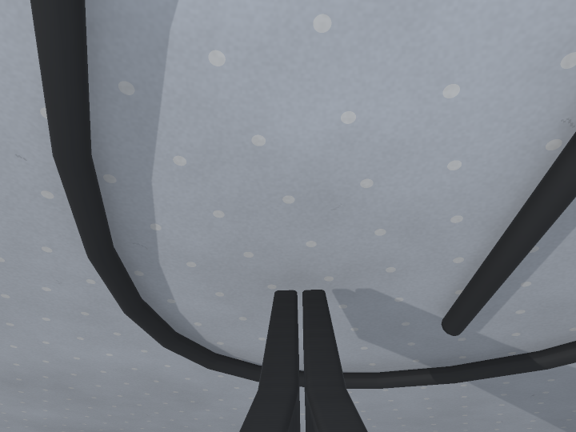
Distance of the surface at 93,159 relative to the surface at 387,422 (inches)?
7.2 inches

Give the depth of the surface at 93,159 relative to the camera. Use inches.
2.6 inches

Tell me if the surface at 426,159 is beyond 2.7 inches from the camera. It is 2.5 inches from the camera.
nope

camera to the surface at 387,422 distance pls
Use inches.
7.5 inches

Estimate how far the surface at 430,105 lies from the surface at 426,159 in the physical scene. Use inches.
0.4 inches

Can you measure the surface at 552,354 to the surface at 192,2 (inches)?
5 inches

